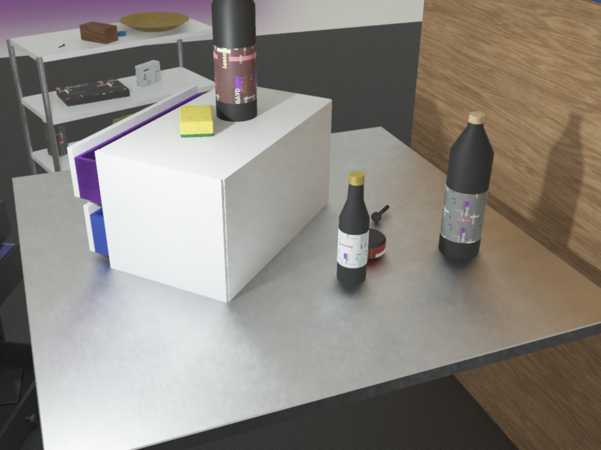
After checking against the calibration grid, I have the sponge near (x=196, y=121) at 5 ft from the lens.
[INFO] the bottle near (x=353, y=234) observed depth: 5 ft
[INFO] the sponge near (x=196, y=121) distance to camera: 5 ft
